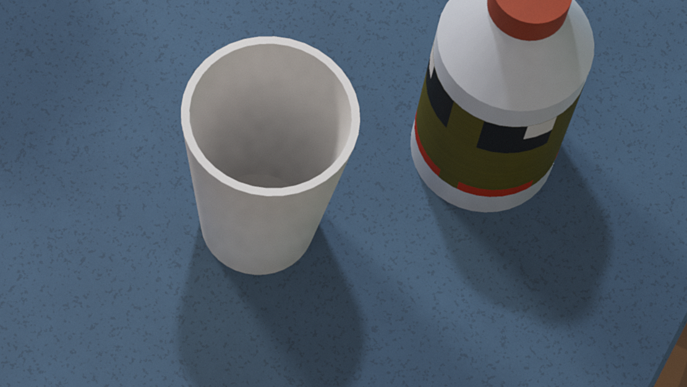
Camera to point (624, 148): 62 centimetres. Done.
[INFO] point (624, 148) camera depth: 62 centimetres.
